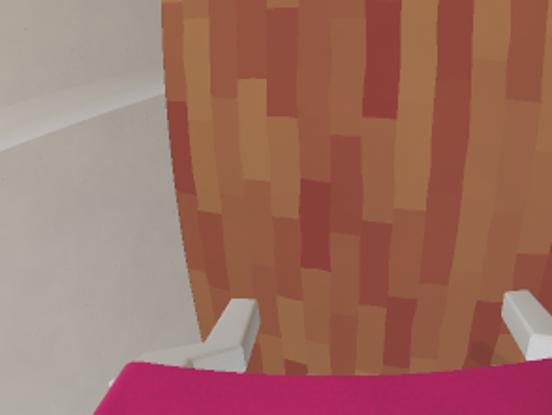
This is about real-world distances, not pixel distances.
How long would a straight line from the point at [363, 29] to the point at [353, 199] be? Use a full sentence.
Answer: The point at [363, 29] and the point at [353, 199] are 89 millimetres apart.
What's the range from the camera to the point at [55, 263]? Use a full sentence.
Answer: In camera coordinates, the point at [55, 263] has a depth of 502 millimetres.
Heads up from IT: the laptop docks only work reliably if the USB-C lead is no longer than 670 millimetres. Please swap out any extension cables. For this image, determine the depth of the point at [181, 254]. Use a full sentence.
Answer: The distance from the camera to the point at [181, 254] is 771 millimetres.
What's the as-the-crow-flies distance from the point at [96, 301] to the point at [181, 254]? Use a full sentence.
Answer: The segment joining the point at [96, 301] and the point at [181, 254] has a length of 215 millimetres.
